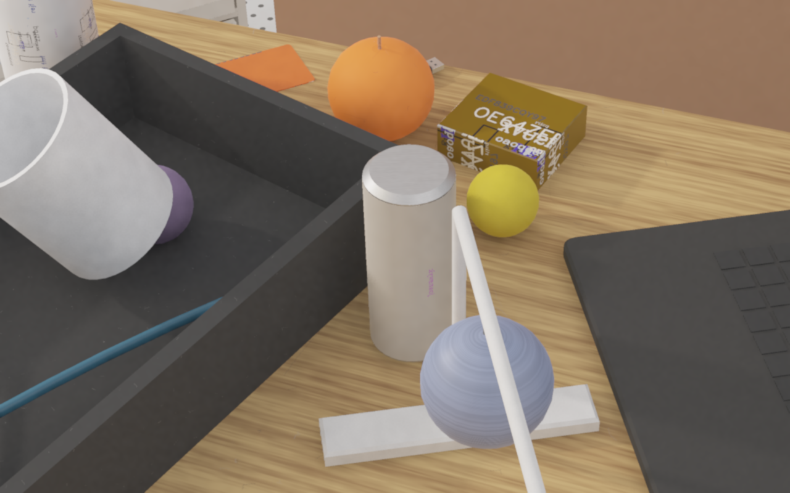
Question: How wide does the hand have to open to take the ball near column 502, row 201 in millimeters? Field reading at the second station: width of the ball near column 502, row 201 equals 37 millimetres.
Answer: 37

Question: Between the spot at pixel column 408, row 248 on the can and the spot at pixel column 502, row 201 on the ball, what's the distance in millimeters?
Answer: 109

